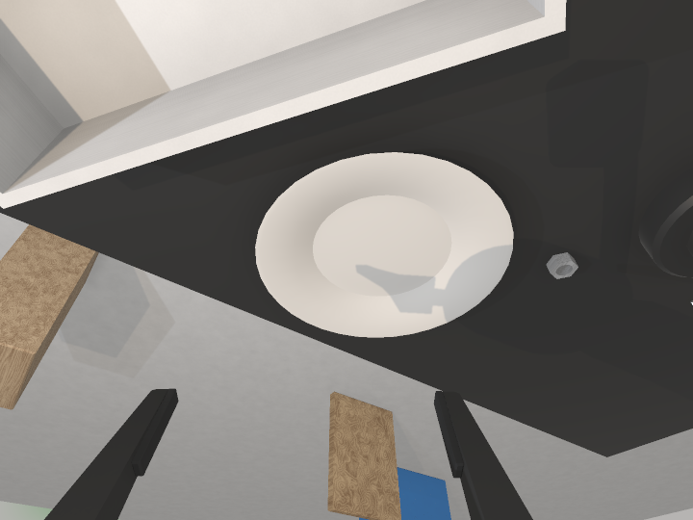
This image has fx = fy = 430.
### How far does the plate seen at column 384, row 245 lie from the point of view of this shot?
About 28.3 centimetres from the camera.

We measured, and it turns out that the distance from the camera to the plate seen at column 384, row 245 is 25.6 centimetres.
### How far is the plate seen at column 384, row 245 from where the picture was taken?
It's 25.6 centimetres.

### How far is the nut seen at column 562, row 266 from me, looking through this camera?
Depth: 27.4 centimetres.

